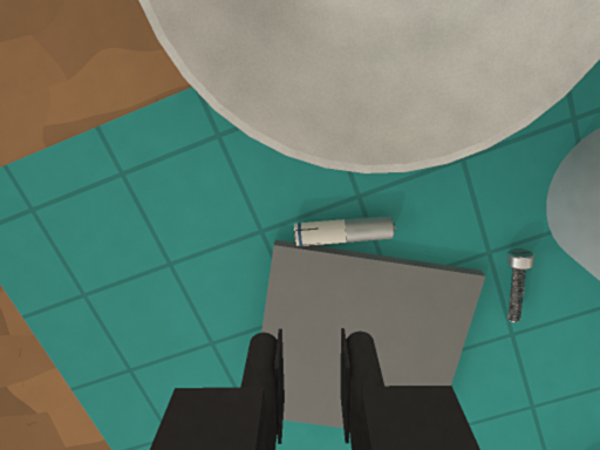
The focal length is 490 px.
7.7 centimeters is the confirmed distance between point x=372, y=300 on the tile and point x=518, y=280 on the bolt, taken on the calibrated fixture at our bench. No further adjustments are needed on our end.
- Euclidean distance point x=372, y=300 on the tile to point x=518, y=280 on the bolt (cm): 7.7
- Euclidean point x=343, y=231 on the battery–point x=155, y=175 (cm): 10.1
